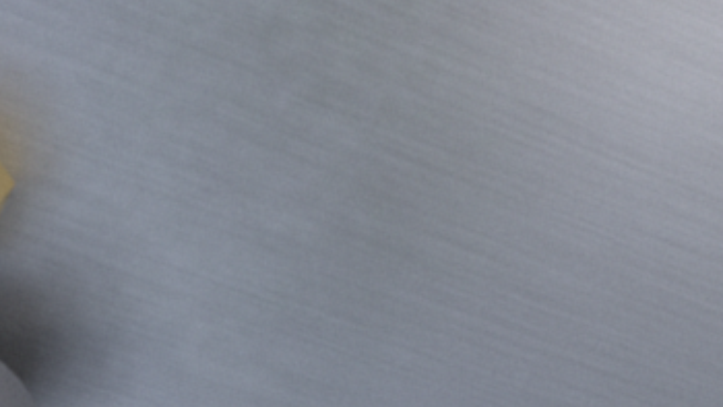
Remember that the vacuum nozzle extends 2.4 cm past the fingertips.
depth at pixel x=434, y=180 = 13.3 cm
